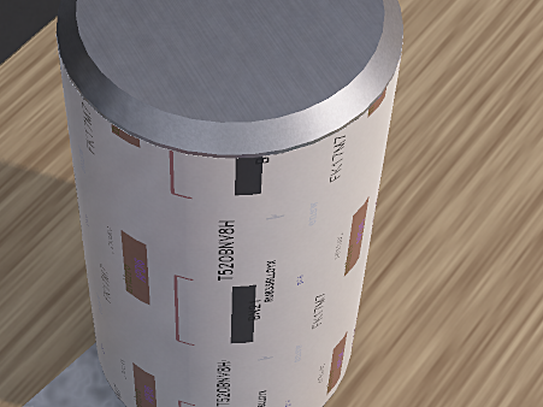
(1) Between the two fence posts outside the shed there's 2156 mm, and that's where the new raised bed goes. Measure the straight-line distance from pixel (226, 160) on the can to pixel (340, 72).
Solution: 26 mm
